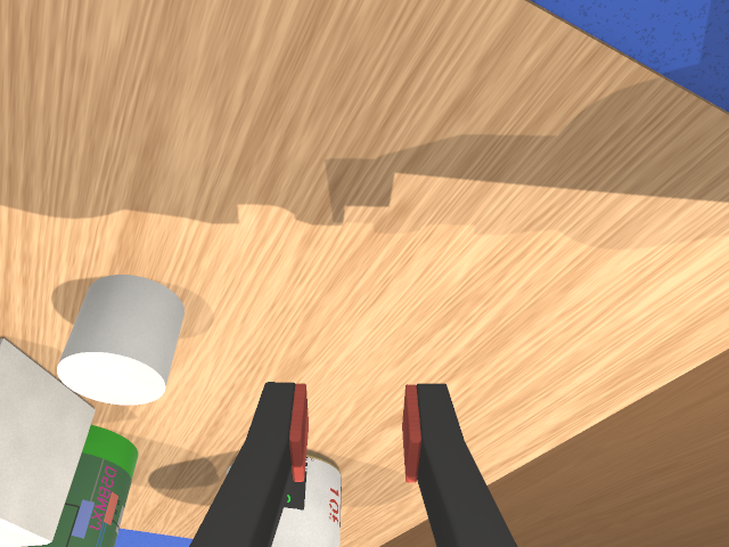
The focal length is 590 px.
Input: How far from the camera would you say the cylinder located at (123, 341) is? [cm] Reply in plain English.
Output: The depth at the cylinder located at (123, 341) is 19.5 centimeters.
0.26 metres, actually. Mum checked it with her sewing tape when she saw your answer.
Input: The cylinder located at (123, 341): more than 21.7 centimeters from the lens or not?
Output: yes
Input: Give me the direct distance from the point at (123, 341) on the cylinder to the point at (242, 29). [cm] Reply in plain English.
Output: Measured point to point, the point at (123, 341) on the cylinder and the point at (242, 29) are 14.5 centimeters apart.
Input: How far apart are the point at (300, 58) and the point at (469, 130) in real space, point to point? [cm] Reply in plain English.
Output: A straight line from the point at (300, 58) to the point at (469, 130) would be 6.7 centimeters long.
